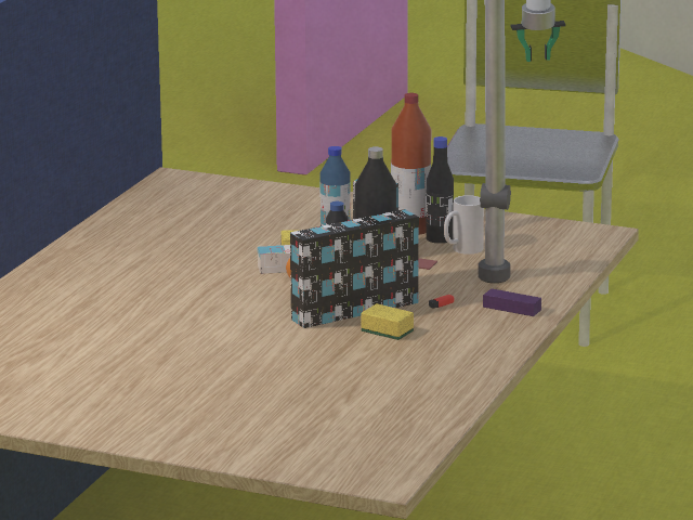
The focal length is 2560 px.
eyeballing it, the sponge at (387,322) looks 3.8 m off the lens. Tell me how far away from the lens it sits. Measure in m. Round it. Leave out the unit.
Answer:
5.1
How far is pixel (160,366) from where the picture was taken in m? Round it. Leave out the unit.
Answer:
5
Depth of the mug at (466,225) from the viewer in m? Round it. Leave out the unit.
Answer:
5.5
